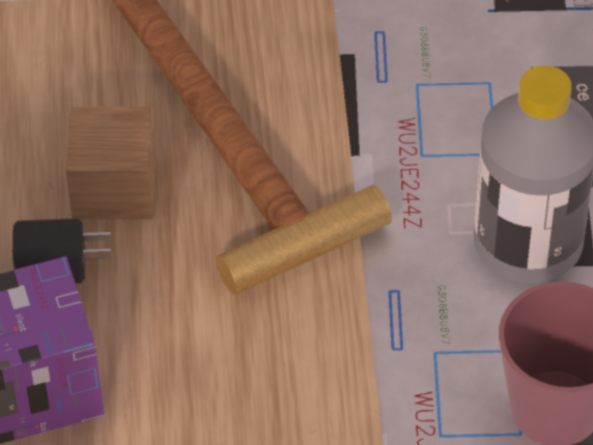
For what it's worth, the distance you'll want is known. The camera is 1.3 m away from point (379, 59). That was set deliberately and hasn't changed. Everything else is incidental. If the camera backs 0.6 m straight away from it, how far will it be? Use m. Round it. That comes to 1.9 m.
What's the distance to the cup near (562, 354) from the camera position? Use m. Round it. Depth: 1.2 m.
